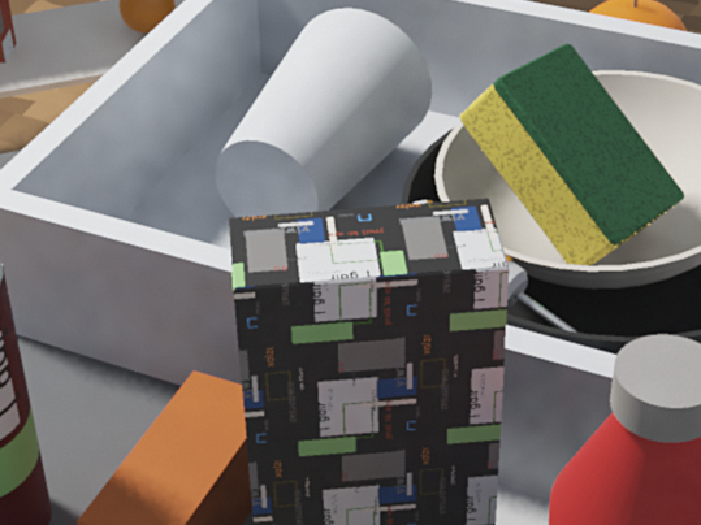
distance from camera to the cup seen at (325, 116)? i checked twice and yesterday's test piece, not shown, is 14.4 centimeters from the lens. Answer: Approx. 74.8 centimeters.
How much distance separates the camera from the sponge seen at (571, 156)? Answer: Approx. 69.1 centimeters.
